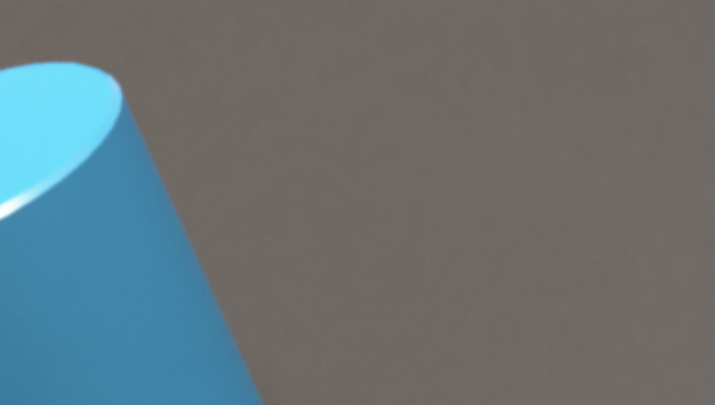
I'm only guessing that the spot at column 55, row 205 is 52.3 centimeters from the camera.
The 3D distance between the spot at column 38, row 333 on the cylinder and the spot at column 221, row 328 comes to 4.1 centimeters.
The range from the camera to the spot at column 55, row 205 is 48.7 centimeters.
